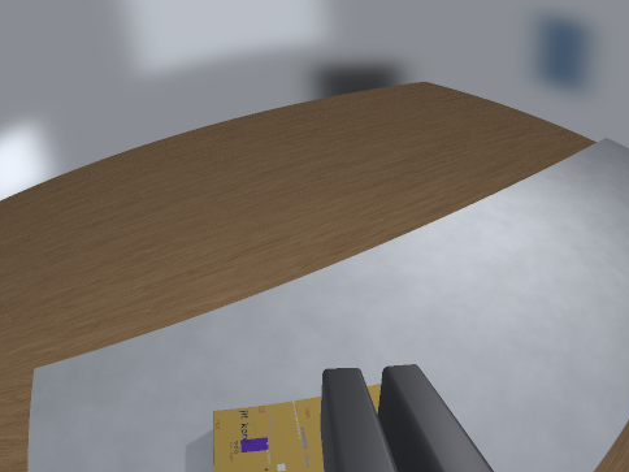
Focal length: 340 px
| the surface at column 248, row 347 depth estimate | 0.461 m. |
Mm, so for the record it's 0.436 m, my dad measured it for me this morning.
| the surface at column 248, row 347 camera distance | 0.436 m. |
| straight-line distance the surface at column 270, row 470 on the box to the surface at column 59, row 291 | 2.134 m. |
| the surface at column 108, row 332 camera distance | 1.476 m. |
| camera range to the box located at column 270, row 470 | 0.272 m. |
